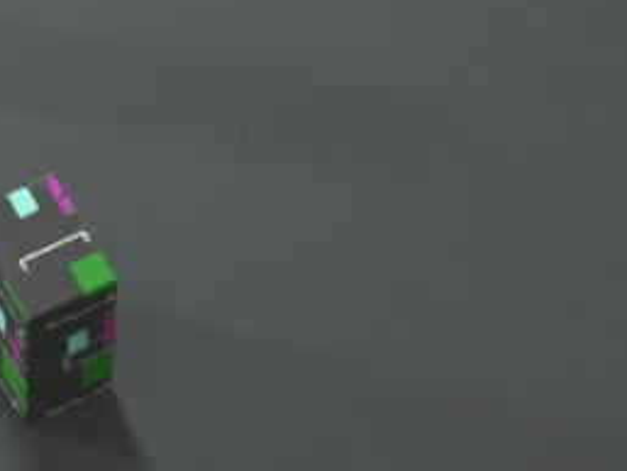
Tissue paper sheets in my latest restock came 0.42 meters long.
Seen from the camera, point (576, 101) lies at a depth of 4.48 meters.
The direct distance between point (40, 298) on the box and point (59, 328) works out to 0.04 meters.
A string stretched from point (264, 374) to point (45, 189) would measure 0.23 meters.
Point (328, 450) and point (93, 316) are 0.2 meters apart.
